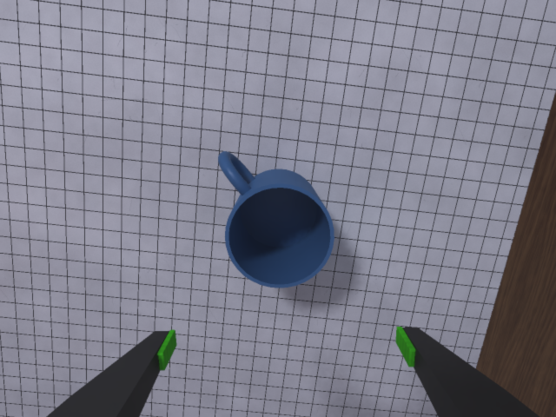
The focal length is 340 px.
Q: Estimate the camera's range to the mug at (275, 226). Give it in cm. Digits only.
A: 35.2
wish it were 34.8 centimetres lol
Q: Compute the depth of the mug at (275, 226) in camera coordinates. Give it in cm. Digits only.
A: 35.2
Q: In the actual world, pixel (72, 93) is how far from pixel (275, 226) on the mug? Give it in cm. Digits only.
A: 23.2
